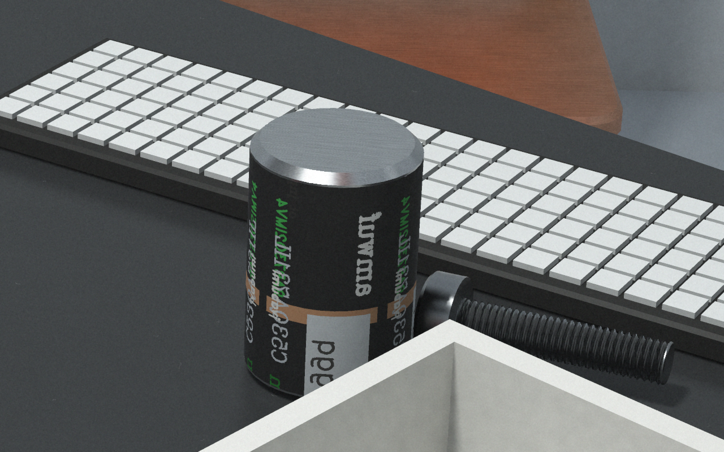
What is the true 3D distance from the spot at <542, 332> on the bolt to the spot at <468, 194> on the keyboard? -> 15.3 centimeters
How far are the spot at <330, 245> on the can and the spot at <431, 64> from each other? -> 156.1 centimeters
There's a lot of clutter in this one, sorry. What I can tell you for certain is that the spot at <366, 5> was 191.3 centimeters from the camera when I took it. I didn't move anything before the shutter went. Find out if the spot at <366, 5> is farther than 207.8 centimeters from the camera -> nope
